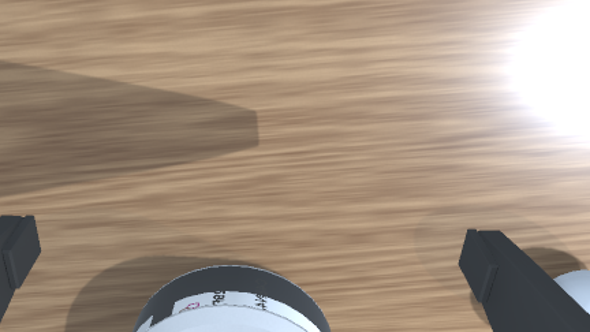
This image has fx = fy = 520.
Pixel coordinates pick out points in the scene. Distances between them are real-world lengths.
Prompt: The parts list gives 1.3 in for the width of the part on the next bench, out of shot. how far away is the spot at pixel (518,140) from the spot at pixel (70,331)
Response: 7.7 in

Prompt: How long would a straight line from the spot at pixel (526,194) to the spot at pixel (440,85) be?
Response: 2.2 in

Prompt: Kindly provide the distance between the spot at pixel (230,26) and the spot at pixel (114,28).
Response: 1.6 in

